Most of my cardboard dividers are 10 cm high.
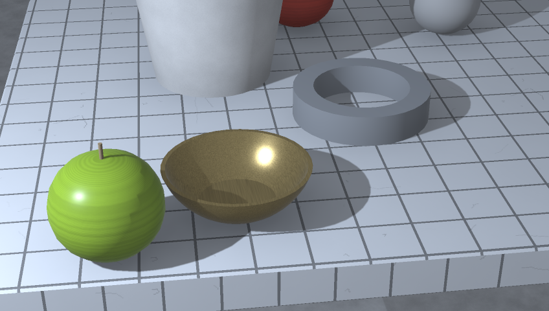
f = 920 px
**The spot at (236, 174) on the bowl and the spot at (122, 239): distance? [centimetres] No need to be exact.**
~13 cm.

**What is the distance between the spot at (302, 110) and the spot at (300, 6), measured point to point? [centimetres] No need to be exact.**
~18 cm.

